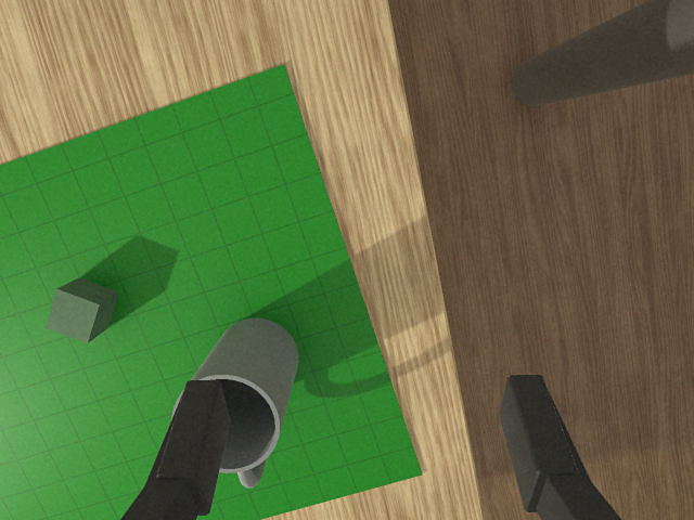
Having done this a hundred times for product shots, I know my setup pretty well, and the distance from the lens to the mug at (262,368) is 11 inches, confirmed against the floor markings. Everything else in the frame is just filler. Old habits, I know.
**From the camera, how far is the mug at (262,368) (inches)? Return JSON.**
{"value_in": 11}

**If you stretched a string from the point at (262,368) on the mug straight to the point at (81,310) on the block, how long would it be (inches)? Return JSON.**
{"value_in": 4.9}

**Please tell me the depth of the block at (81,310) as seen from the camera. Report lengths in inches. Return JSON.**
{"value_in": 12.5}

